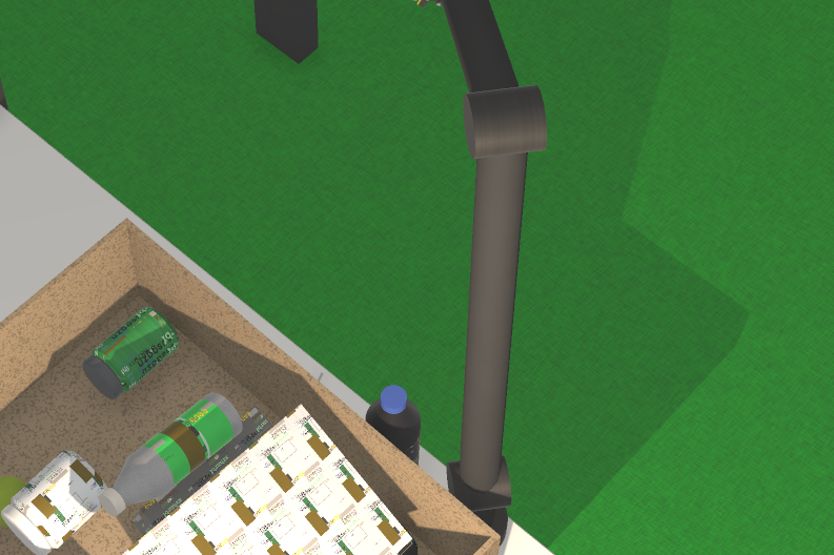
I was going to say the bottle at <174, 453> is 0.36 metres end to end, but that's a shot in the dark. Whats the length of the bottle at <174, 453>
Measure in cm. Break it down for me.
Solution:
Depth ≈ 226.4 cm
Endpoints: (104, 508), (233, 405)
Apparent span = √((233 − 104)² + (508 − 405)²) = 165 px
Focal length ≈ 2010 px
Physical span = depth × apparent span ÷ focal length = 226.4 × 165 ÷ 2010 = 18.6 cm
